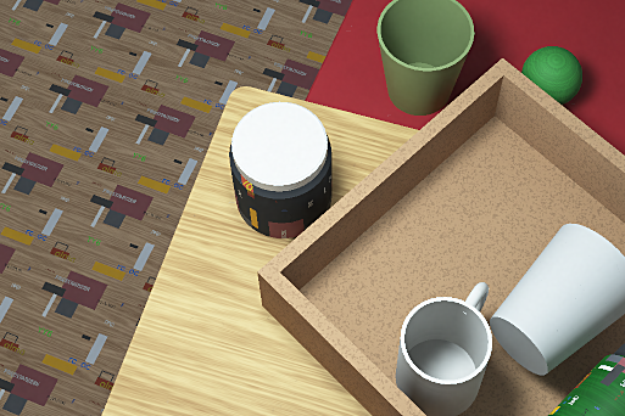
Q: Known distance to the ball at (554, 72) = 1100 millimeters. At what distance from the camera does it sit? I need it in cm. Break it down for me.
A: Depth = 110.0 cm, as given
Answer: 110.0 cm
